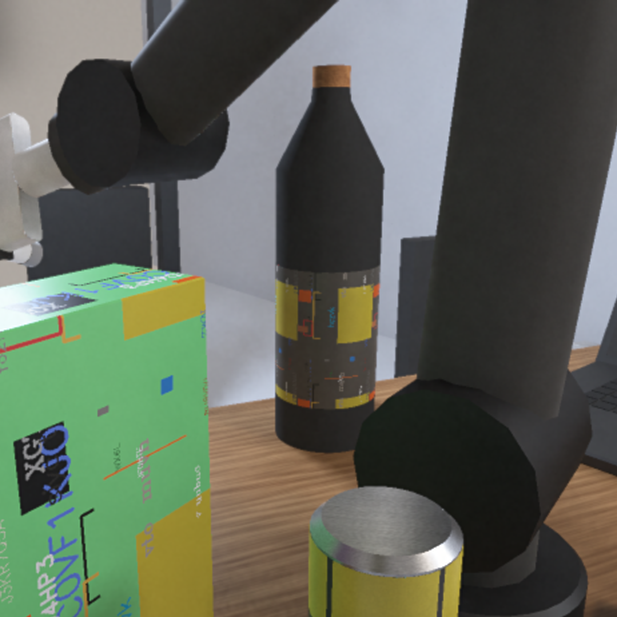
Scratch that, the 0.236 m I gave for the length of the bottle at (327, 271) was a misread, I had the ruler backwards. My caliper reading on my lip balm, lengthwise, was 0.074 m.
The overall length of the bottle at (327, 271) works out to 0.31 m.
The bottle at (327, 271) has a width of 0.084 m.
